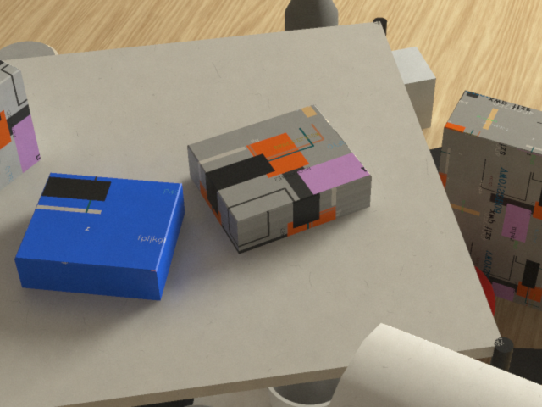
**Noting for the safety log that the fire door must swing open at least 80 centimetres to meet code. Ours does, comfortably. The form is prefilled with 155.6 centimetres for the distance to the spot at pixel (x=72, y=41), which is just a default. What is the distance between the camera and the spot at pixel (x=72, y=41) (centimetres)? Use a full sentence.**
The range from the camera to the spot at pixel (x=72, y=41) is 134.6 centimetres.

